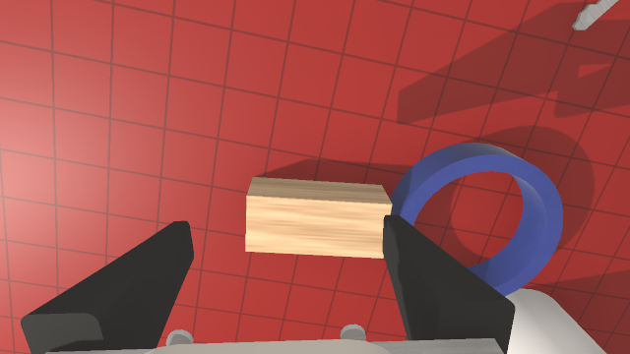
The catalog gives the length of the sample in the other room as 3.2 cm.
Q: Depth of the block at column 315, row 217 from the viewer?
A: The block at column 315, row 217 is at a depth of 19.8 cm.
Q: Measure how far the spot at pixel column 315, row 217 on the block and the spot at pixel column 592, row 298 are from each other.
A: Going straight from the spot at pixel column 315, row 217 on the block to the spot at pixel column 592, row 298 covers 20.8 cm.
